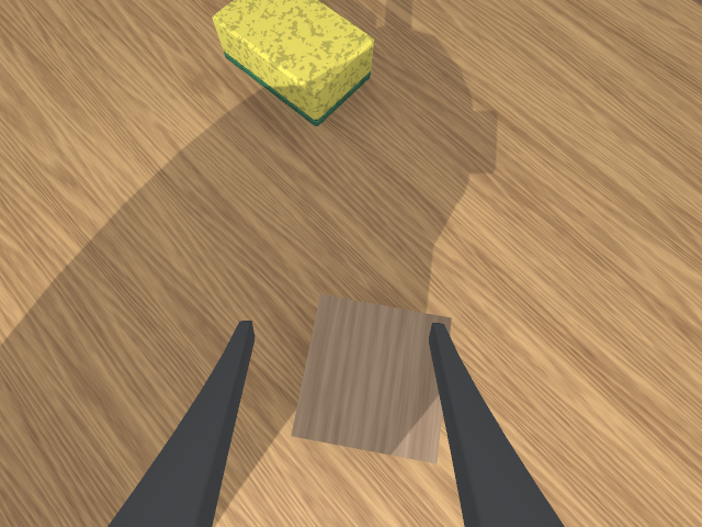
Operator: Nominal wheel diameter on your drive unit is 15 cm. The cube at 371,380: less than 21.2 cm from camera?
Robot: Yes.
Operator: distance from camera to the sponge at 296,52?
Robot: 26 cm, roughly.
